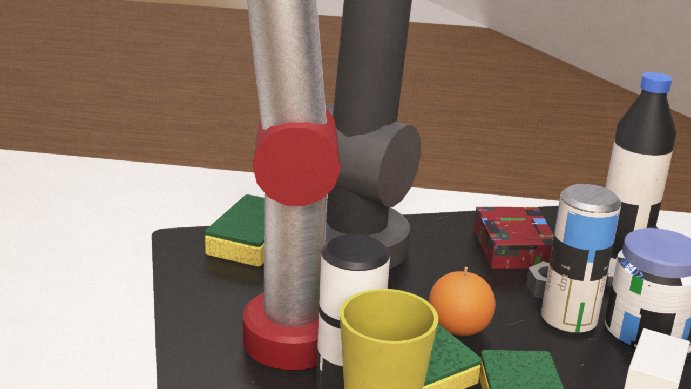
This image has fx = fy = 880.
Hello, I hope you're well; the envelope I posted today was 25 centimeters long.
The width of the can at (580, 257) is 5 centimeters.
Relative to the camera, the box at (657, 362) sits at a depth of 71 centimeters.
